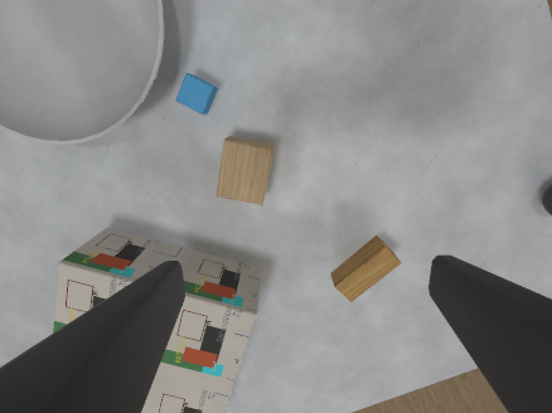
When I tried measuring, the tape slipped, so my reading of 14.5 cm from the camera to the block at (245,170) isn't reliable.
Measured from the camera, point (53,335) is 7.3 cm away.
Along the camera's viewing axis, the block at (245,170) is 28 cm out.
